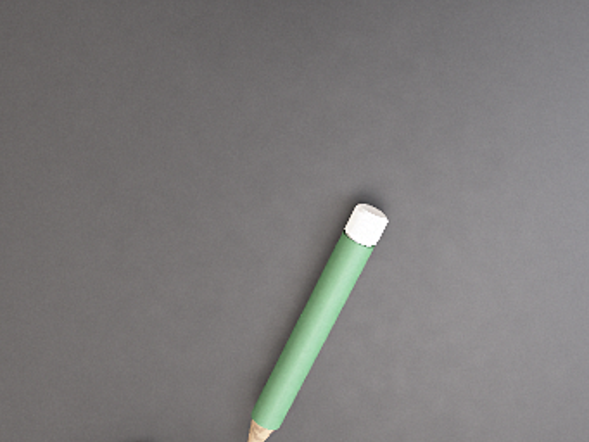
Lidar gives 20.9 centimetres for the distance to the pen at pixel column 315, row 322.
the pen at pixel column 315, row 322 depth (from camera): 20.9 centimetres
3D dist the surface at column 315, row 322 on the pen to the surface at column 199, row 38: 7.5 centimetres
